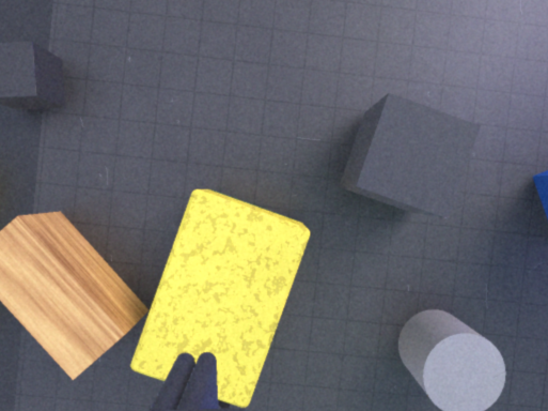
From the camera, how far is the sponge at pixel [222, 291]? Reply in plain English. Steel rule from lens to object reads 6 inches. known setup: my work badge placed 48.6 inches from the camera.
Along the camera's viewing axis, the sponge at pixel [222, 291] is 6 inches out.
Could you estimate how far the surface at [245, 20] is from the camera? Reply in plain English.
The distance between the lens and the surface at [245, 20] is 7.1 inches.
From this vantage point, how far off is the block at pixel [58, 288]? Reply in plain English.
The camera is separated from the block at pixel [58, 288] by 6.1 inches.
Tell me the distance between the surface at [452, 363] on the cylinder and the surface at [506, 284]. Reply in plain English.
As the crow flies, the surface at [452, 363] on the cylinder to the surface at [506, 284] is 2.3 inches.
